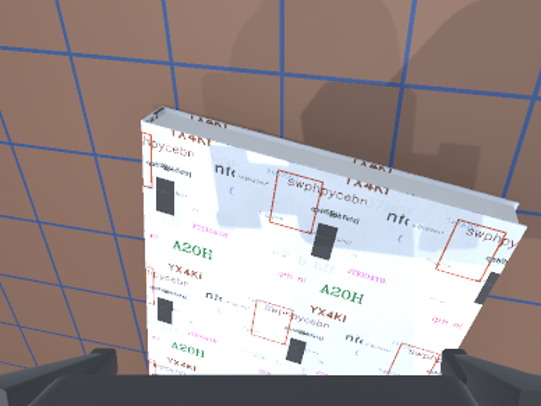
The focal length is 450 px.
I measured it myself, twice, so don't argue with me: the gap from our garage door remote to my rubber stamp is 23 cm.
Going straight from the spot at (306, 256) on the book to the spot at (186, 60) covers 10.1 cm.
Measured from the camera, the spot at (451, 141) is 18.3 cm away.
